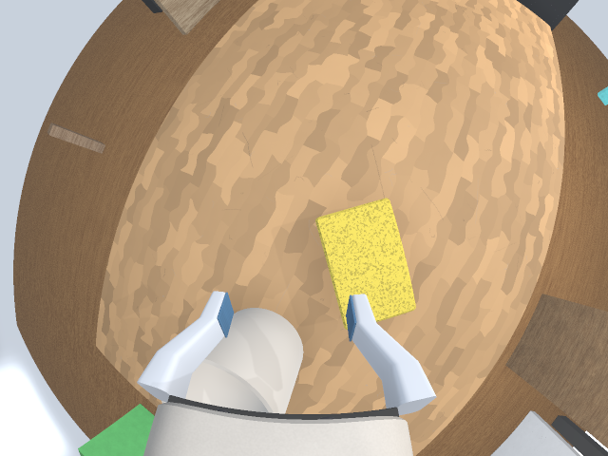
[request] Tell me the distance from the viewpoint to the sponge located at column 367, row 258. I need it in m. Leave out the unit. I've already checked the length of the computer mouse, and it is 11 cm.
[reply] 0.178
